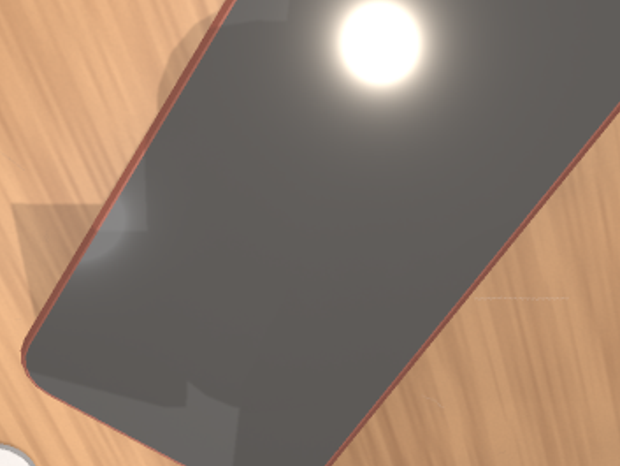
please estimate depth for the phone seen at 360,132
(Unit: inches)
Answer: 5.1
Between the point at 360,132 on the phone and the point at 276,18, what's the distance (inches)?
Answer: 1
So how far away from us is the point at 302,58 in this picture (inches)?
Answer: 5
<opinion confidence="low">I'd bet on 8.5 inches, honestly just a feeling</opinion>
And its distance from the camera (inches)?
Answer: 5
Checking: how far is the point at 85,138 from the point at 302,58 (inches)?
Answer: 2
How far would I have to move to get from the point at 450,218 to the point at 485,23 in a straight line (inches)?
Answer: 1.6
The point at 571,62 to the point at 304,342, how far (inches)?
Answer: 3.2
